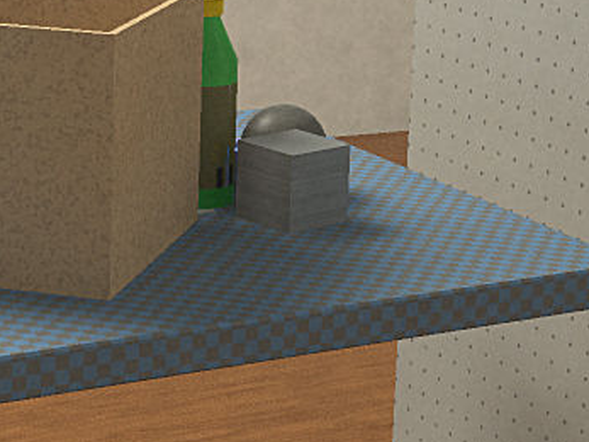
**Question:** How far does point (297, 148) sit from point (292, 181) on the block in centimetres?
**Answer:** 3cm

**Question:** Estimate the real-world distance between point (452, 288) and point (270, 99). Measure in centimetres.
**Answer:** 419cm

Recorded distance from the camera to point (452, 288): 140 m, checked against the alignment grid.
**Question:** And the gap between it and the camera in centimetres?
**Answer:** Roughly 136cm. The 140 m figure must have the wrong number or unit.

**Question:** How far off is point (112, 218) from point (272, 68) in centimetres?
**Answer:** 424cm

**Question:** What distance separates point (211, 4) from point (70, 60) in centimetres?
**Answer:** 24cm

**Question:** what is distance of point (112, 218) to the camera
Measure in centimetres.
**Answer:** 129cm

